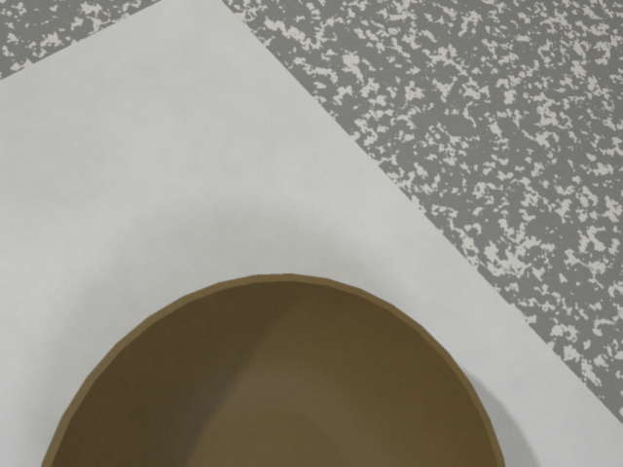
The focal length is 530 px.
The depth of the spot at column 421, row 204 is 28.8 cm.
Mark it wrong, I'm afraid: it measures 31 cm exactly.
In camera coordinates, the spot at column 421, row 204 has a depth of 31 cm.
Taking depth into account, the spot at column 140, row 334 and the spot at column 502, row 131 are 25.6 cm apart.
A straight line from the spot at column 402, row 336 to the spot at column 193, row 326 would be 8.9 cm long.
